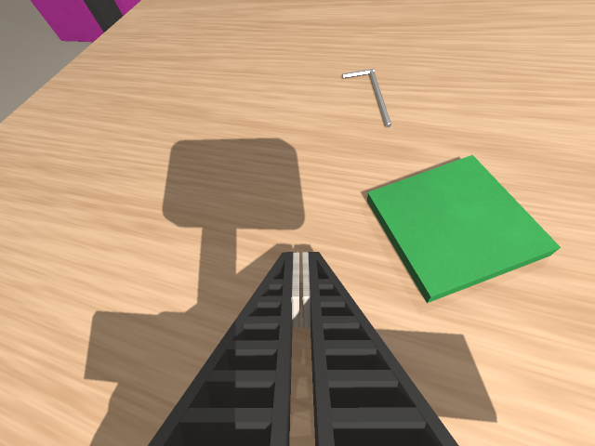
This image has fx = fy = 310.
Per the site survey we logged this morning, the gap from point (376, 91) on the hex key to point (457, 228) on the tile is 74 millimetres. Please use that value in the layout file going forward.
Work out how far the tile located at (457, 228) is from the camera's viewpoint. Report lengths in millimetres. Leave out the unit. 90
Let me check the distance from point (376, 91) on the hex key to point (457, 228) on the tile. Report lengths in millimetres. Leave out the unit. 74
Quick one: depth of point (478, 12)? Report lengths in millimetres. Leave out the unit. 158
